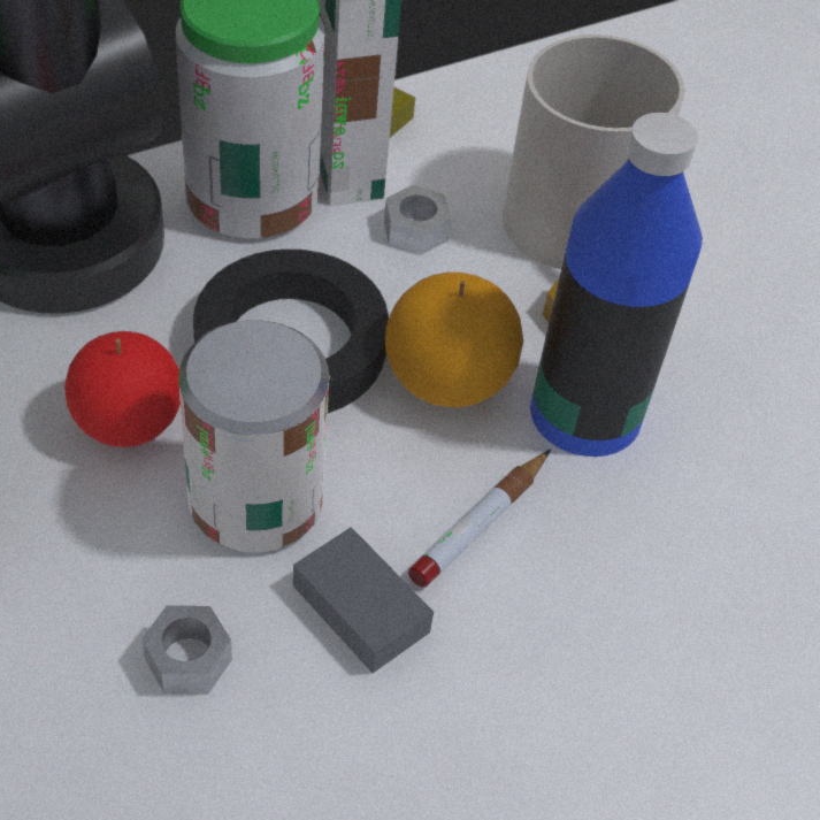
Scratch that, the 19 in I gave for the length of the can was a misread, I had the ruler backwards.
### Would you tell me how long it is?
roughly 4.9 in

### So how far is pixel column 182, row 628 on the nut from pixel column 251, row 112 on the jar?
roughly 12.1 in

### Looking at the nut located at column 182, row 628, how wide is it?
roughly 1.7 in

